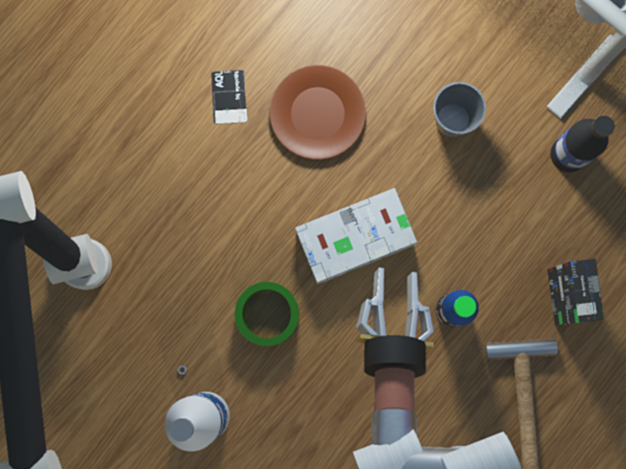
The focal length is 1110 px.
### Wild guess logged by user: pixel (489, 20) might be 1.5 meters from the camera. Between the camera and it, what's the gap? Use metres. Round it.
1.8

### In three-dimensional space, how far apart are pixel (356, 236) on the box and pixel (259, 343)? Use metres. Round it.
0.2

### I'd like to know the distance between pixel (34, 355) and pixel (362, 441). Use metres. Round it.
0.6

